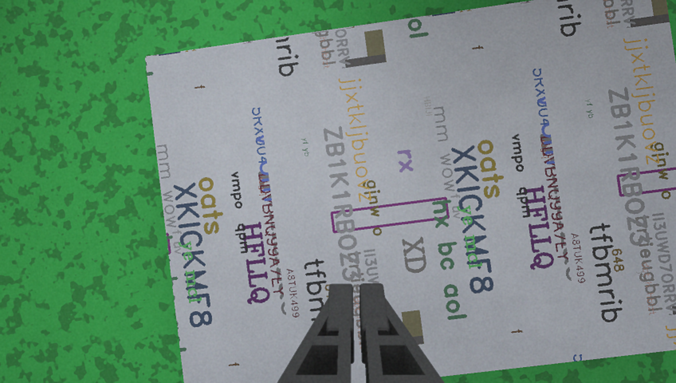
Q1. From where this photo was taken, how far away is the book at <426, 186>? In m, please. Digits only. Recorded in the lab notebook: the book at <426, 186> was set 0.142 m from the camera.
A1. 0.142

